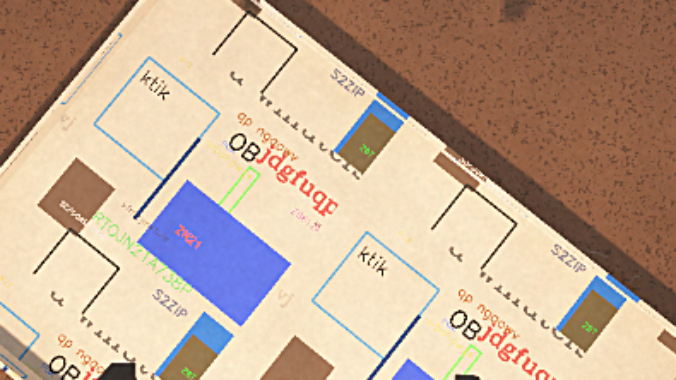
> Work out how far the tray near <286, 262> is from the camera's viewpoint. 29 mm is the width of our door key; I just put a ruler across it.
about 277 mm
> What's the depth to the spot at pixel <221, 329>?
about 278 mm
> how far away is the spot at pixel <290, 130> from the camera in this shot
about 277 mm
